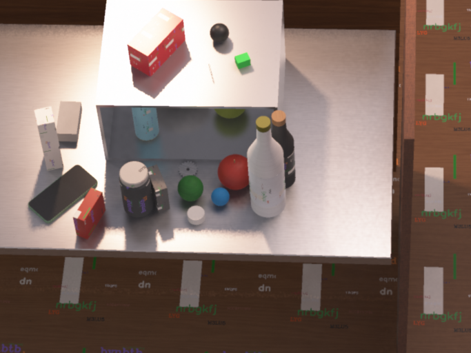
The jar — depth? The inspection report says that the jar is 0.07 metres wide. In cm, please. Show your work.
Physical span: about 7.0 cm (your figure)
Opposite edges: (120, 191), (150, 187)
Apparent span = sqrt((150 - 120)^2 + (191 - 187)^2) = 30 px
Focal length: about 2060 px
Distance from the camera = focal length * physical span / apparent span = 2060 * 7.0 / 30 = 480.7 cm
